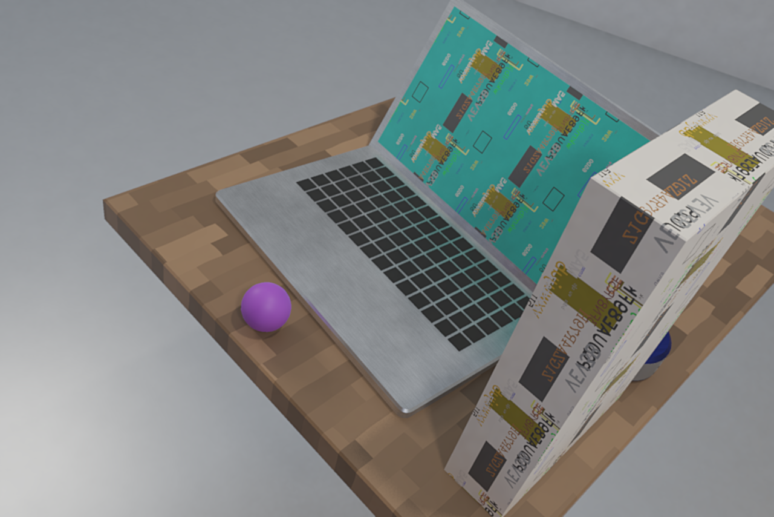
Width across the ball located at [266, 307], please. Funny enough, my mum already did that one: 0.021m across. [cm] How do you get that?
Actual size = 2.1 cm, as given
So the width is 2.1 cm.
